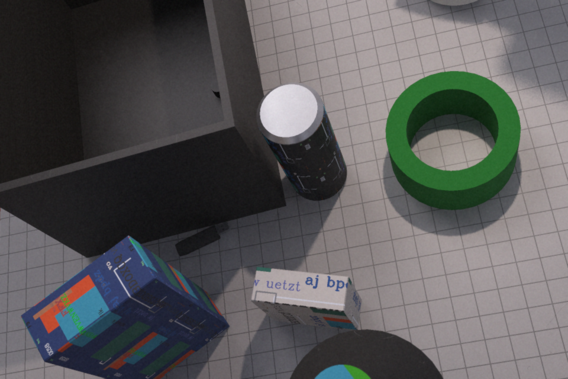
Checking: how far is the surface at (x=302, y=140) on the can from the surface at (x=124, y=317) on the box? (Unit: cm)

18 cm

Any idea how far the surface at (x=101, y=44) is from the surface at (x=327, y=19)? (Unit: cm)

25 cm

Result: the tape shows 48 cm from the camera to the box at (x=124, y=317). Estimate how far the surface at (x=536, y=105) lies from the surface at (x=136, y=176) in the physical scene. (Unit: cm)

34 cm

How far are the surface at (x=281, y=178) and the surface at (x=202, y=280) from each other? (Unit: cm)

11 cm

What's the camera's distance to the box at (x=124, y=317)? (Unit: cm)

48 cm

